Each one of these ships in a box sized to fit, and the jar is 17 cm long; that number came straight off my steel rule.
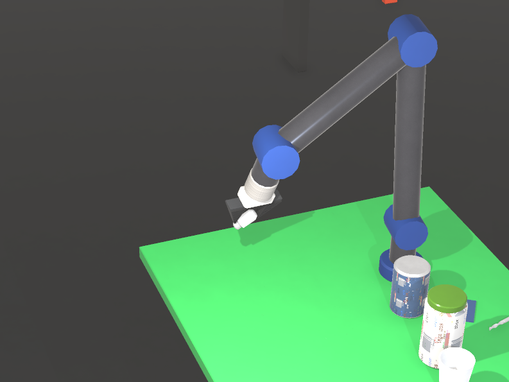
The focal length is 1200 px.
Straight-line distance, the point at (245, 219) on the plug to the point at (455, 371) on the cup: 54 cm.
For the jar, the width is 8 cm.
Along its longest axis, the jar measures 17 cm.
